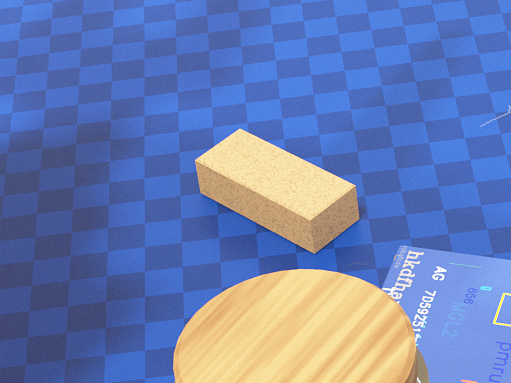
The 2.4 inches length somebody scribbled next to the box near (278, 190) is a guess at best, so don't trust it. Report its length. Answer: Roughly 3 inches at its longest.
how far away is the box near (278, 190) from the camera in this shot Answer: I'd say 30.3 inches.
